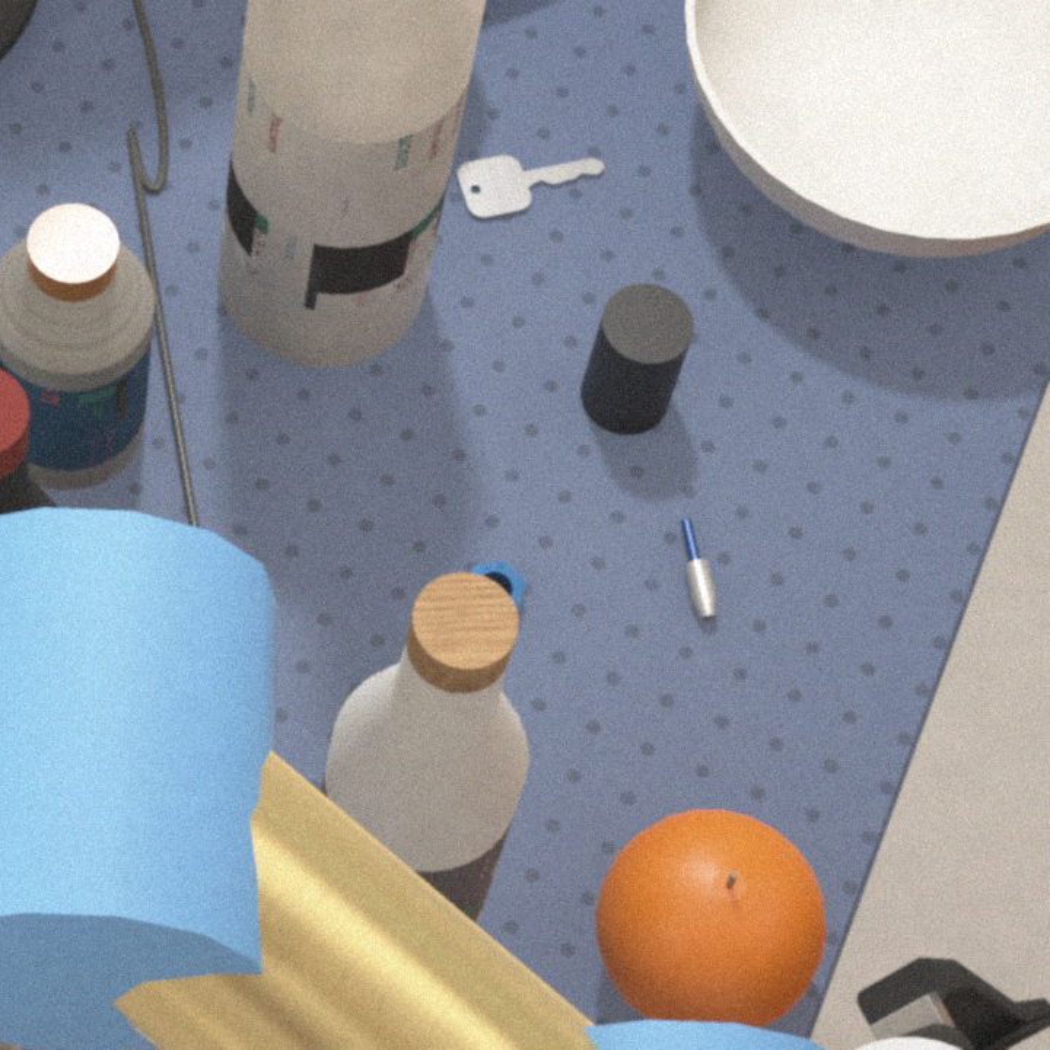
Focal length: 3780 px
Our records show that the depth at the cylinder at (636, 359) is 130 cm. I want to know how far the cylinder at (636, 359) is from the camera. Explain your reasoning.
Distance = 130.0 cm (as stated)
No estimate is needed, so the answer is 130.0 cm.
